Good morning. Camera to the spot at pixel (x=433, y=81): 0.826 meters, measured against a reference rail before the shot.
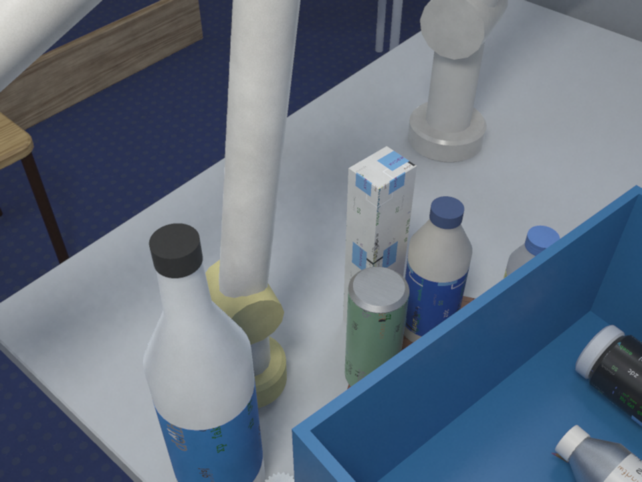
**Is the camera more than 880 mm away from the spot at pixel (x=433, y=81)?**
No

